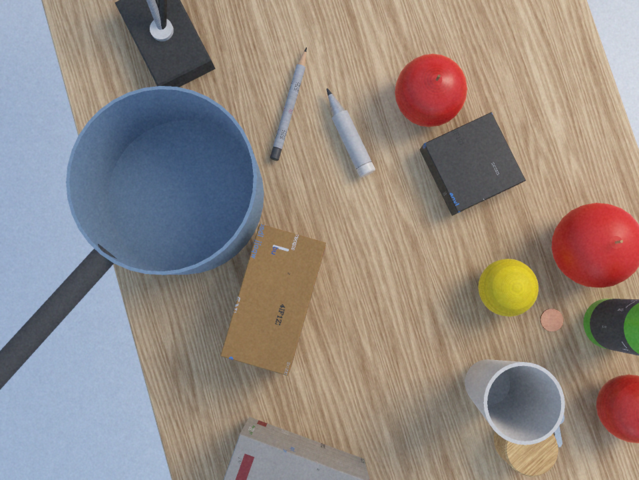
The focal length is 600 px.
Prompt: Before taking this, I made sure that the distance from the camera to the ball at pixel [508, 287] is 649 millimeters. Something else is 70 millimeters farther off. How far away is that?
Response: Going by the figure you gave, it's 719 millimeters.

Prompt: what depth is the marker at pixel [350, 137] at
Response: The depth is 707 millimeters.

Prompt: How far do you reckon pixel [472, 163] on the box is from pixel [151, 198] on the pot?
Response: It comes to 380 millimeters.

